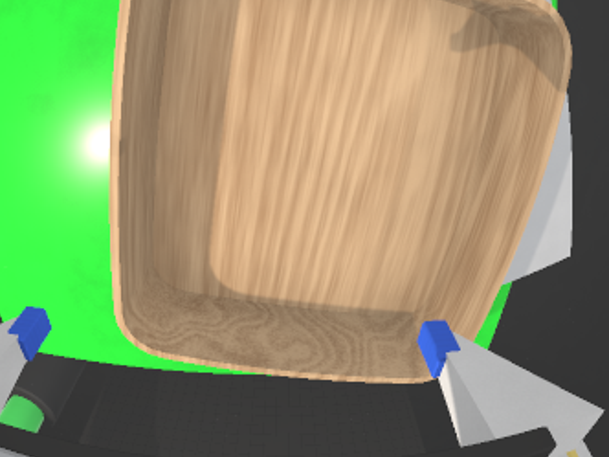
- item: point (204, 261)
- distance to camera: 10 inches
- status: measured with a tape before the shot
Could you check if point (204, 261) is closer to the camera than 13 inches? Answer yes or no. Yes.
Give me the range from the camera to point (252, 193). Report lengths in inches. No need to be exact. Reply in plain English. The depth is 9 inches.
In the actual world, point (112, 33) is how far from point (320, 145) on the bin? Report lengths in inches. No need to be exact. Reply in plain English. I get 5 inches.
